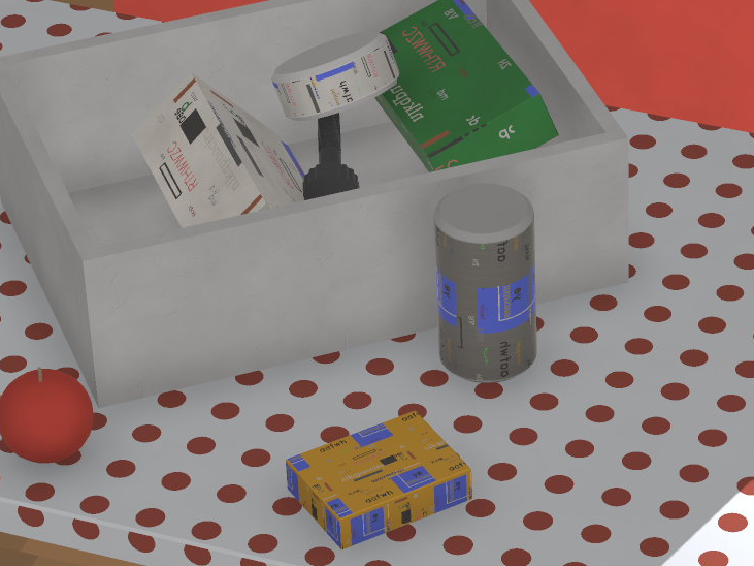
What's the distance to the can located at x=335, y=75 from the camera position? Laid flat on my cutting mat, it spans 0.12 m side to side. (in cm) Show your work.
Actual span ≈ 12.0 cm, as given
Edge pixels: (278, 98), (392, 54)
Span in the image = √((392 - 278)² + (98 - 54)²) = 122 px
Focal length ≈ 3810 px
Depth = focal length · actual span / span in the image = 3810 · 12.0 / 122 = 374.8 cm
